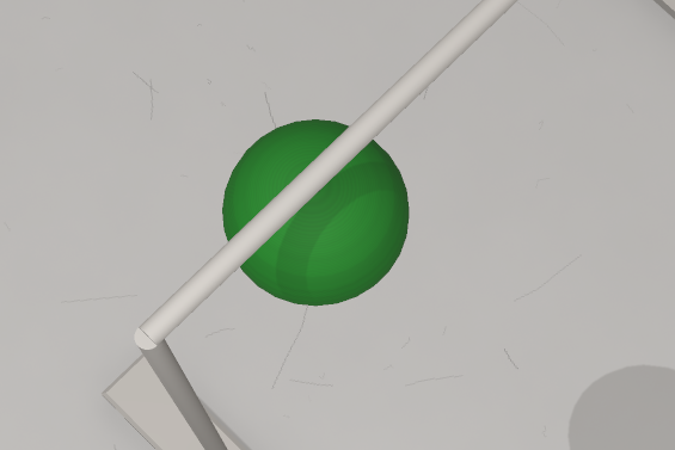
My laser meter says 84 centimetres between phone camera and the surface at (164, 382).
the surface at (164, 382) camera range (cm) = 84
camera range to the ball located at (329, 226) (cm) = 80.3
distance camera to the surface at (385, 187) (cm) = 81.7
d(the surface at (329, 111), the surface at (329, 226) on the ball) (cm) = 49.8
